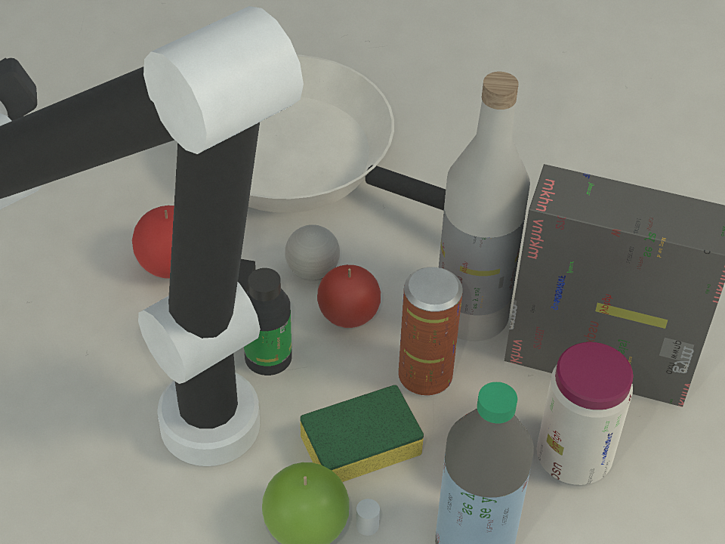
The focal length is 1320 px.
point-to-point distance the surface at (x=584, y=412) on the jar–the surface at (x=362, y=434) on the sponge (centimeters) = 21
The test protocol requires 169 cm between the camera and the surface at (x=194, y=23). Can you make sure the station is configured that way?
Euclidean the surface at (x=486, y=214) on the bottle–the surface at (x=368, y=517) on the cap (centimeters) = 29
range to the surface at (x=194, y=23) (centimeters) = 165
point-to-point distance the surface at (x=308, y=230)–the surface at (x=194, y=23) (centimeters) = 44
